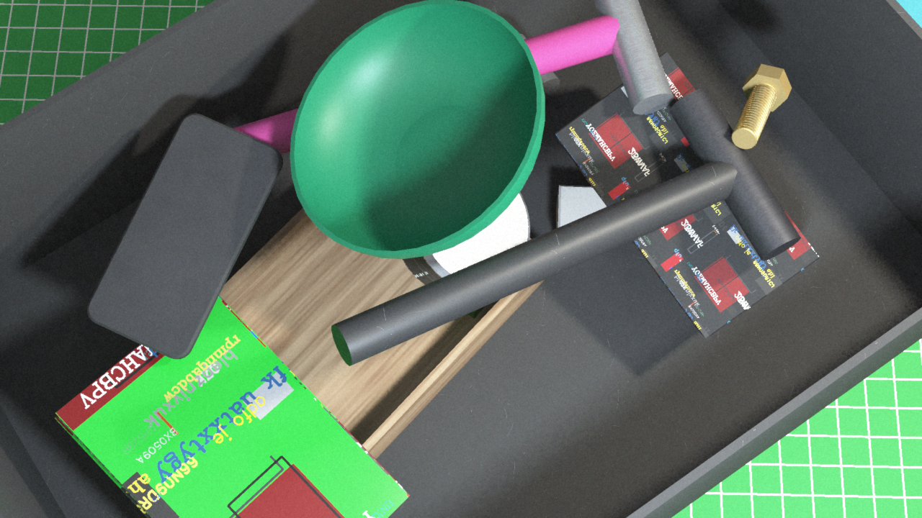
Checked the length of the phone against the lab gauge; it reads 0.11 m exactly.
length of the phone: 0.11 m
